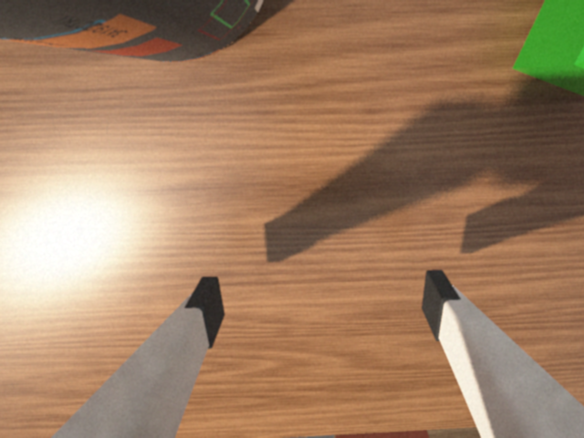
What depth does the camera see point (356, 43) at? approx. 11.6 cm
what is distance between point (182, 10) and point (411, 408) approx. 21.3 cm
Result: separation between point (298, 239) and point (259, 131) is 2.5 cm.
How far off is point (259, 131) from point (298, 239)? 2.5 cm
